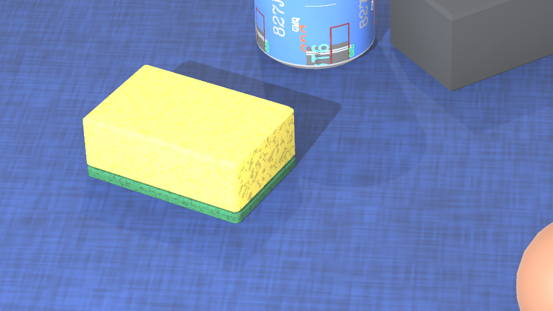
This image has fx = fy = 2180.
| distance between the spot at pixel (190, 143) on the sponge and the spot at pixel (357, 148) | 10 centimeters |
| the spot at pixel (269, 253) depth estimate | 105.1 centimeters |
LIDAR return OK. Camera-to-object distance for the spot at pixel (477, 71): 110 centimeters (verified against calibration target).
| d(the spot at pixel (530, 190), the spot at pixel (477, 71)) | 9.5 centimeters |
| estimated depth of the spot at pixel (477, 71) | 110 centimeters |
